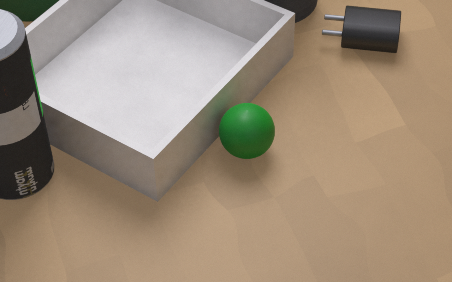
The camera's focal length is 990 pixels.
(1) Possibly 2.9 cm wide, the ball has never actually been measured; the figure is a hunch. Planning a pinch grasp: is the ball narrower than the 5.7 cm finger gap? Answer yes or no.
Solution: yes
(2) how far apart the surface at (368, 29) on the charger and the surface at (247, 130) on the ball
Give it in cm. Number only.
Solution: 15.4
